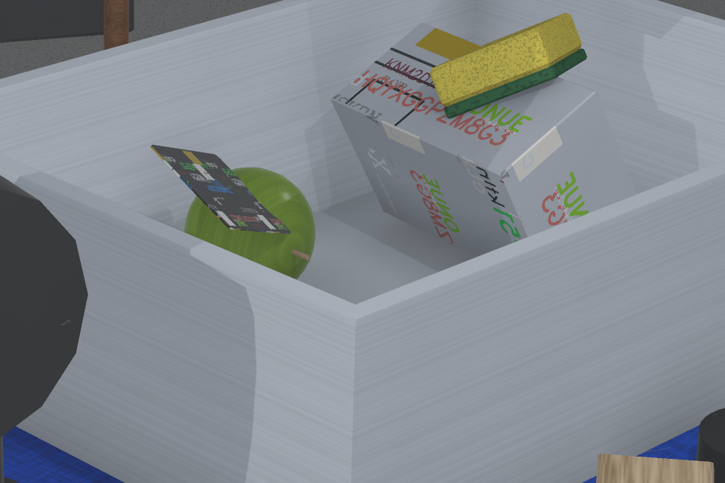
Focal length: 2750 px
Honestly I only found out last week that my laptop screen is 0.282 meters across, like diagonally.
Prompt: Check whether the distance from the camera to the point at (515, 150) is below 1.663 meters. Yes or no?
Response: yes

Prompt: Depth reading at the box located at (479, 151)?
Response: approx. 1.306 meters

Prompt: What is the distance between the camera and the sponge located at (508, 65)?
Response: approx. 1.319 meters

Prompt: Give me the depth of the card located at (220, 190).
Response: approx. 1.264 meters

